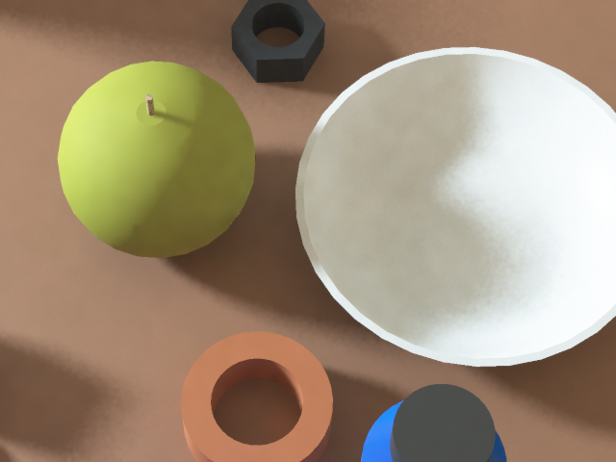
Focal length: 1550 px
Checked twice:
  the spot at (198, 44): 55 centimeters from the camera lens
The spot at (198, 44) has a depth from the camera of 55 centimeters.
